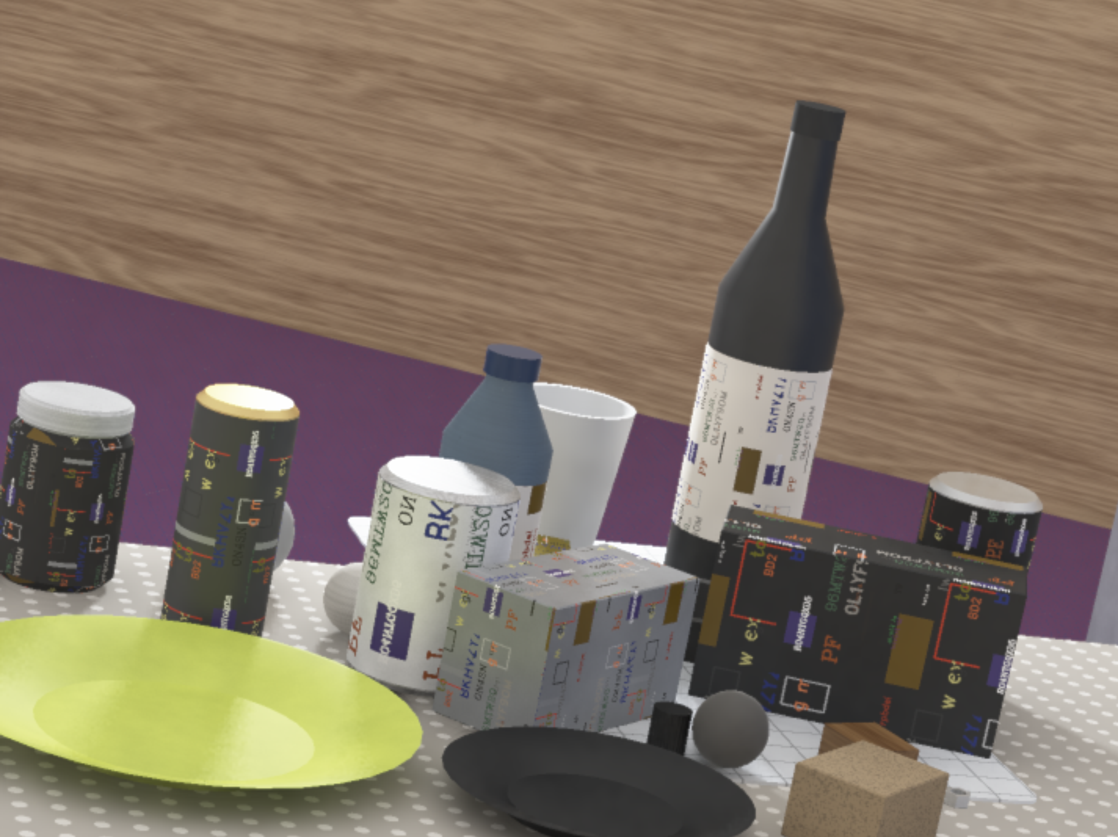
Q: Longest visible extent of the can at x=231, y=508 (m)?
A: 0.12 meters, roughly.
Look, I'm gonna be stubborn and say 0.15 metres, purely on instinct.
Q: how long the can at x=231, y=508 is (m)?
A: It's 0.12 meters long.
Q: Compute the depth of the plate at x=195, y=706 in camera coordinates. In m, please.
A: It's 1.65 meters away.
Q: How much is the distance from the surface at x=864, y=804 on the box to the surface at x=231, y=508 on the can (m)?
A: Around 0.36 meters.
